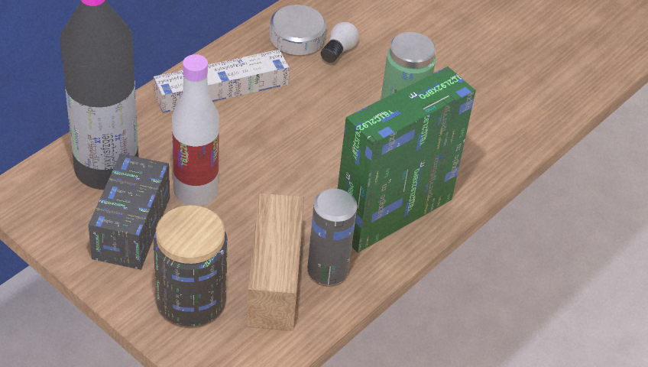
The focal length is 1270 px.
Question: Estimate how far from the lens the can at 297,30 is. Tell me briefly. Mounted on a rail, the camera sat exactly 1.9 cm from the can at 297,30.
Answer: That 1.9 cm doesn't fit this picture. I'd estimate 1.9 metres.

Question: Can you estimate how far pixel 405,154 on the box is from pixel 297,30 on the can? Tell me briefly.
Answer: About 0.4 metres apart.

